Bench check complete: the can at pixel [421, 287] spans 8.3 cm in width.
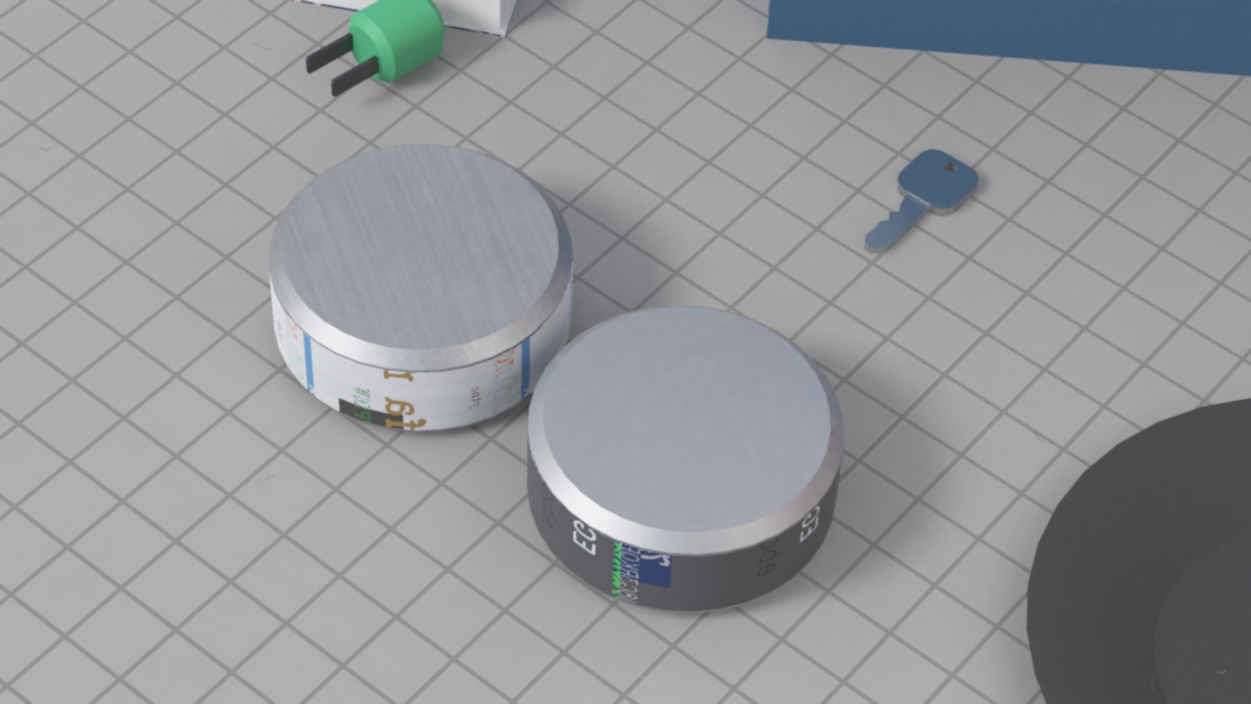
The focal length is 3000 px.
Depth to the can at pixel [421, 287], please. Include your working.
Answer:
True span ≈ 8.3 cm (from the question)
Opposite edges: (271, 288), (572, 288)
Apparent span = 572 - 271 = 301 px
Depth = focal length · true span / apparent span = 3000 · 8.3 / 301 = 82.7 cm
